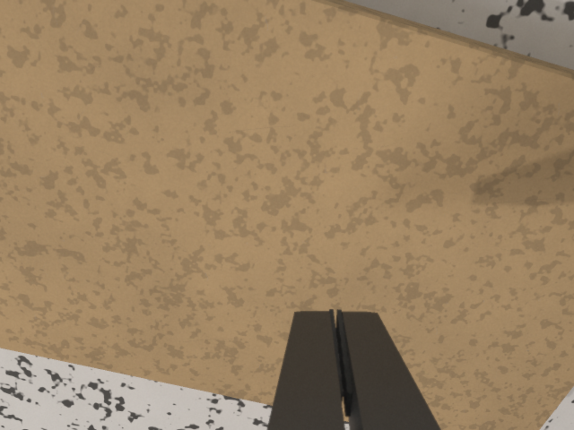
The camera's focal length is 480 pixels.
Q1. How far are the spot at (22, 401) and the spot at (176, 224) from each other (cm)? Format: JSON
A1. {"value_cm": 14.4}

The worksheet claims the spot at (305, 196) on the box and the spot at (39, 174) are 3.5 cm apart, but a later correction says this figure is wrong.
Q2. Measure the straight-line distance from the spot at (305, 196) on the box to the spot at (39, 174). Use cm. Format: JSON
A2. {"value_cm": 7.6}

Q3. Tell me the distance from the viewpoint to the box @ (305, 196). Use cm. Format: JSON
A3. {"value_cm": 13.8}

